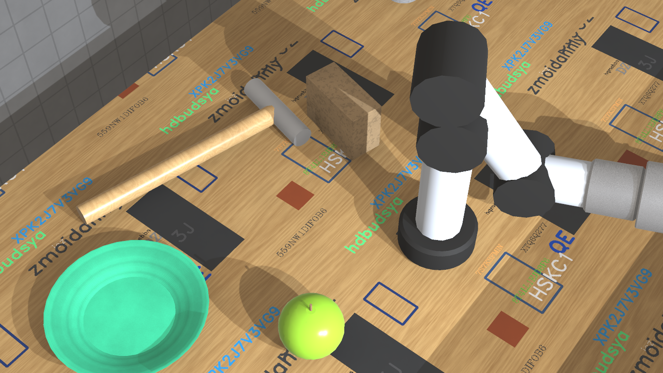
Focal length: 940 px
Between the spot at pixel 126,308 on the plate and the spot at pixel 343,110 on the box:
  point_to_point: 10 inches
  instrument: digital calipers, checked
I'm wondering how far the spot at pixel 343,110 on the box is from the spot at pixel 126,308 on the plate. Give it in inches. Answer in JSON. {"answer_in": 10}
